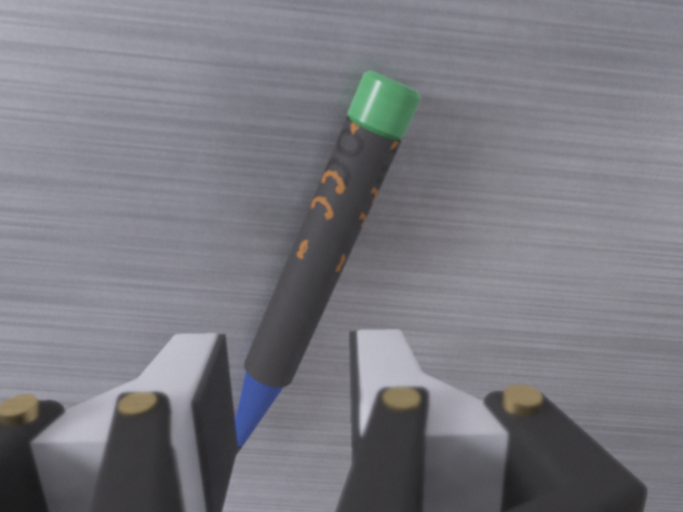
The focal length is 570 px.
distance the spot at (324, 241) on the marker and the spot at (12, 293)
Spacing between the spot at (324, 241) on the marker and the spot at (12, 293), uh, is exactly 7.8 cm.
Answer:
7.8 cm.
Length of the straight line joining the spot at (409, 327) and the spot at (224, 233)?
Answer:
Roughly 5.1 cm.
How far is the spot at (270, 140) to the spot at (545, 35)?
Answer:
Roughly 6.2 cm.
